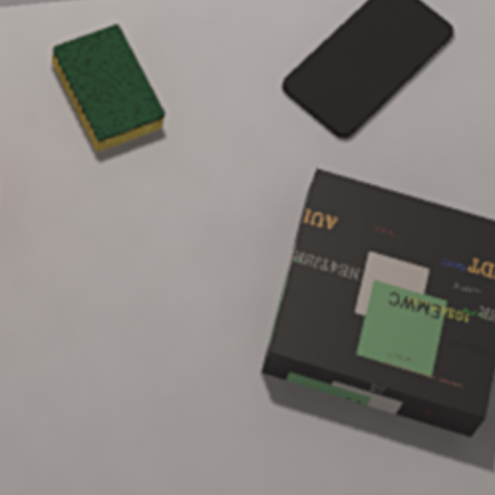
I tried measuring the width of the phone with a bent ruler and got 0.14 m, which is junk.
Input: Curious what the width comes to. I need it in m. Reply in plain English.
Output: Just about 0.07 m.
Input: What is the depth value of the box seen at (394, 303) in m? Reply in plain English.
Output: About 1.51 m from the camera.
